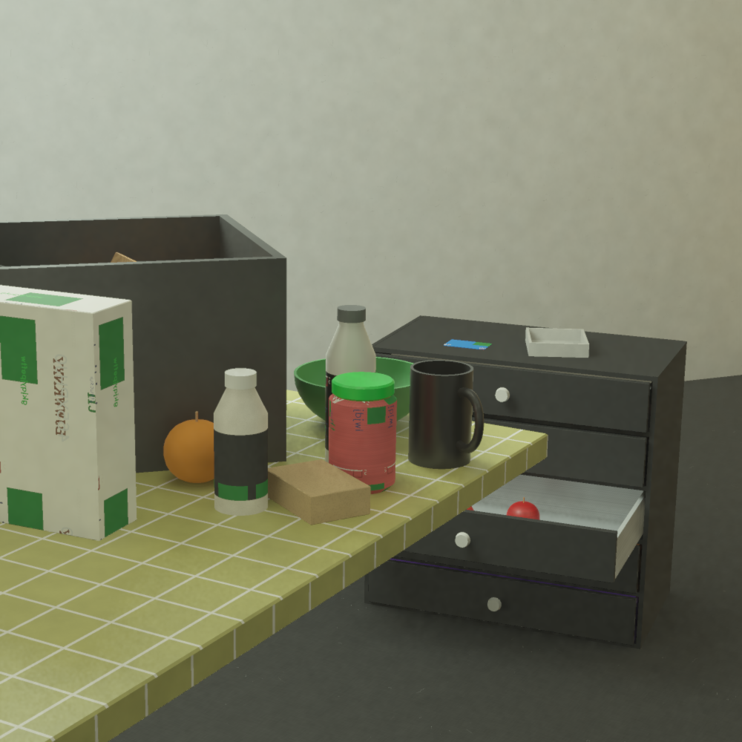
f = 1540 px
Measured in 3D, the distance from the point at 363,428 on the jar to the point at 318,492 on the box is 0.1 meters.
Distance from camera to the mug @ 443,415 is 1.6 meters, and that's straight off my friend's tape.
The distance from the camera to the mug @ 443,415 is 1.6 meters.
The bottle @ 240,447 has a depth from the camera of 1.5 meters.
